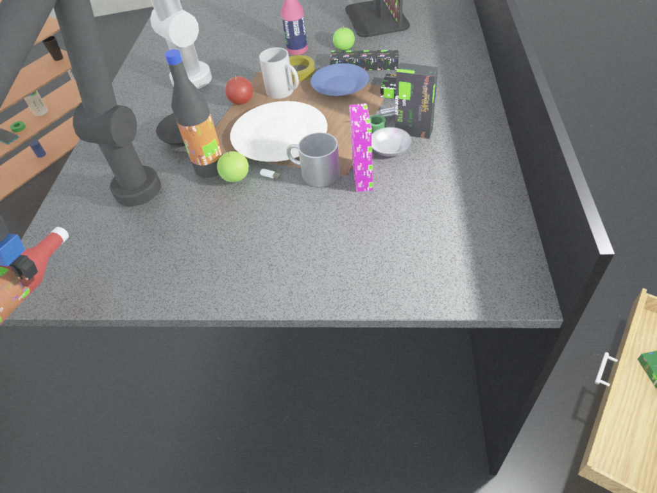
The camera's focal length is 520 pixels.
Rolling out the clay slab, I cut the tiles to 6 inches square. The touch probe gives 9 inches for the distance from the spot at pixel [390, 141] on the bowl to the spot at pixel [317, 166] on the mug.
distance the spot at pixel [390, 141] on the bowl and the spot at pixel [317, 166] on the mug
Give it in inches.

9 inches

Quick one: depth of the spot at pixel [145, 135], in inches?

approx. 53 inches

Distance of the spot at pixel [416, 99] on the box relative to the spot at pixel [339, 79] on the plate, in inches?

approx. 13 inches

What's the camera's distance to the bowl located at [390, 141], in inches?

approx. 49 inches

